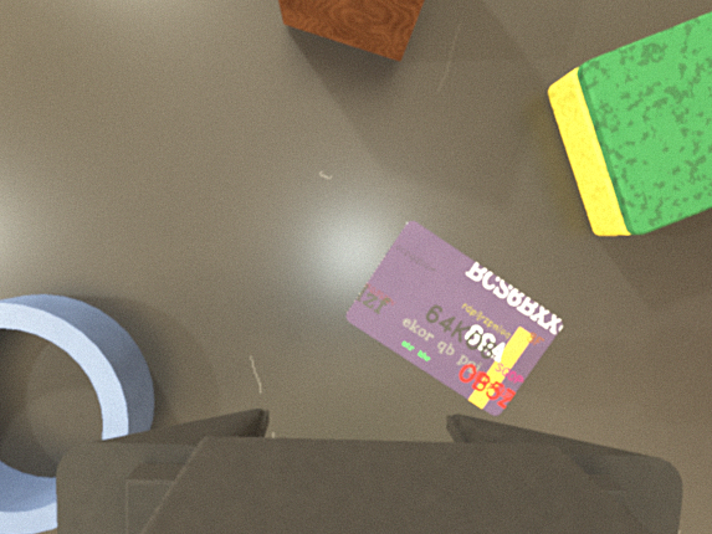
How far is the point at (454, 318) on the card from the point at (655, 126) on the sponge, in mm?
Approximately 106 mm.

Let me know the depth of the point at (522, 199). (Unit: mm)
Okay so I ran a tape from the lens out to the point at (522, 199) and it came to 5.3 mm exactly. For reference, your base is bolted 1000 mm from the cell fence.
About 186 mm, going by the photo. Is 5.3 mm a typo?

